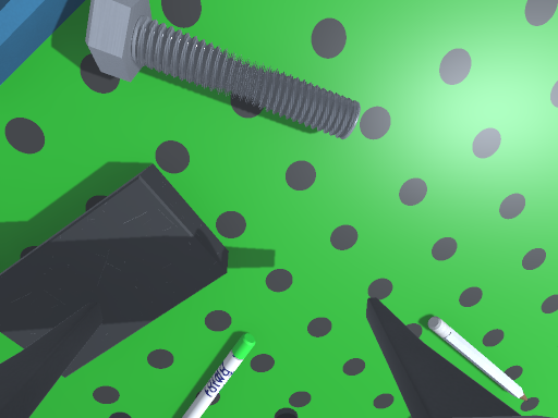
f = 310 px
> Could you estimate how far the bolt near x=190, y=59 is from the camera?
approx. 4.1 in
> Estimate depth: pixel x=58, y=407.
approx. 7 in
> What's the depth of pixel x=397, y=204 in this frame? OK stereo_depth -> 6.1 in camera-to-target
6.1 in
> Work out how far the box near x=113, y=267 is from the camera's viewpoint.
approx. 5 in
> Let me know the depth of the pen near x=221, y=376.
approx. 6.8 in
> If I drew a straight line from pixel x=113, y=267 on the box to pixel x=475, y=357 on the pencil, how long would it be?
approx. 8.2 in
